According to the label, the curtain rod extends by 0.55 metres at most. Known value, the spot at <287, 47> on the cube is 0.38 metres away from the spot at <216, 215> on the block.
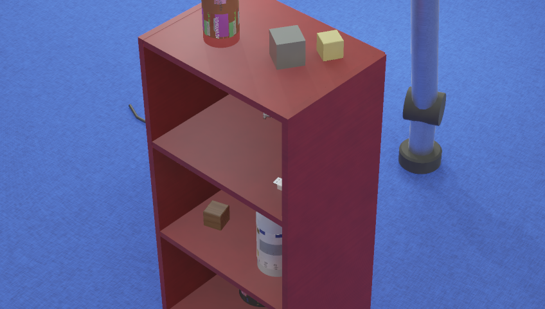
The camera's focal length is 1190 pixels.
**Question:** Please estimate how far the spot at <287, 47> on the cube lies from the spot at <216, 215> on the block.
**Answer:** 0.38 metres

